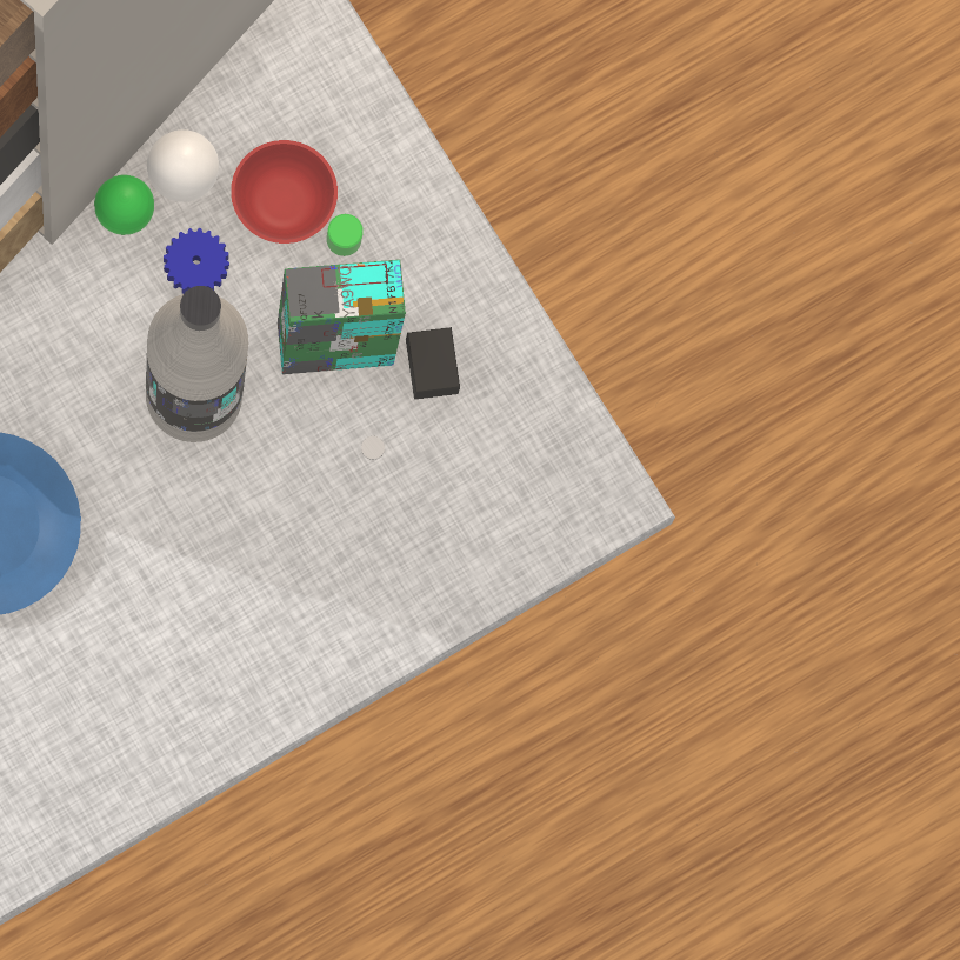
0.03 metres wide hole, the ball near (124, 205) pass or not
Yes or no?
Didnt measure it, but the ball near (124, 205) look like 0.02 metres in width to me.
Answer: no
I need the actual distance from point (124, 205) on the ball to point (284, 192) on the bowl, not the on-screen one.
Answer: approximately 0.14 metres
